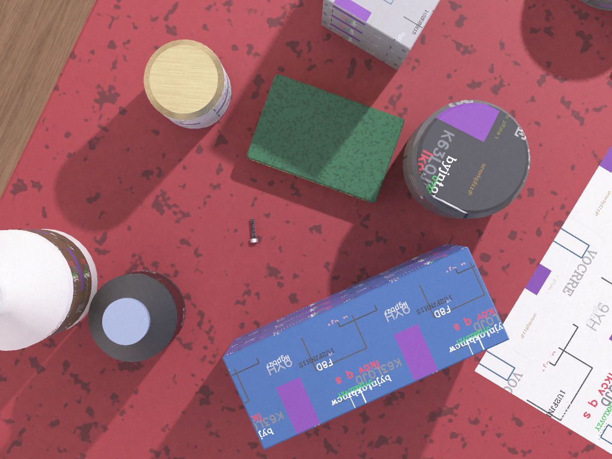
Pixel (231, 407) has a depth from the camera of 1.45 metres.
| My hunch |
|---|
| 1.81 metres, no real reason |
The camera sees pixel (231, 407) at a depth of 1.45 metres.
